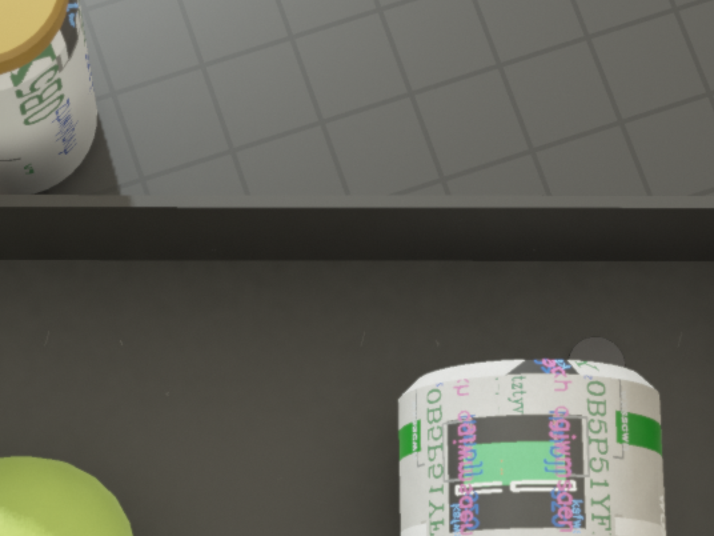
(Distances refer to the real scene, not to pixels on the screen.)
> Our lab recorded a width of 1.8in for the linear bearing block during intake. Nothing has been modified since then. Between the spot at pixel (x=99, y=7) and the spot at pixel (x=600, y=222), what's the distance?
Around 8.3in.
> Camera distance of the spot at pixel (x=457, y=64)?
About 33.3in.
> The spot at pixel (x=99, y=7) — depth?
It's 33.2in away.
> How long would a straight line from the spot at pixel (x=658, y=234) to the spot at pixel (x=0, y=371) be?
About 9.5in.
